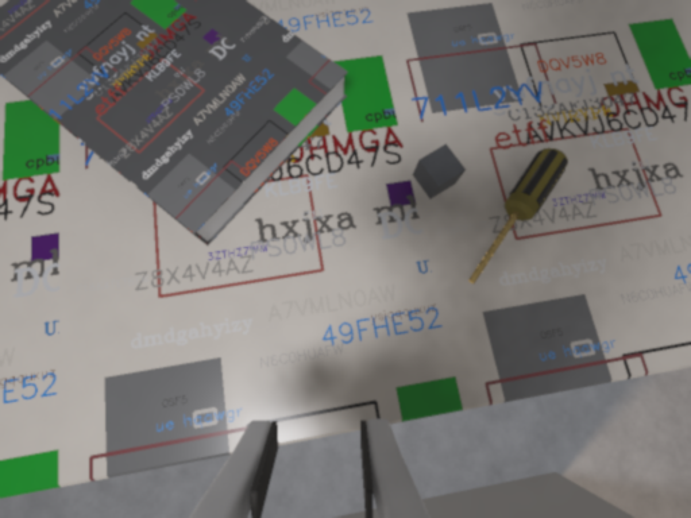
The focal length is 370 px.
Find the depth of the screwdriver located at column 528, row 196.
0.245 m.
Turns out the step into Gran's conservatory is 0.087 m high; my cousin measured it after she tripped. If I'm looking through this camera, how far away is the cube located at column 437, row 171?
0.246 m.
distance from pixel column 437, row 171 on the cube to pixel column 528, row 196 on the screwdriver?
0.062 m.
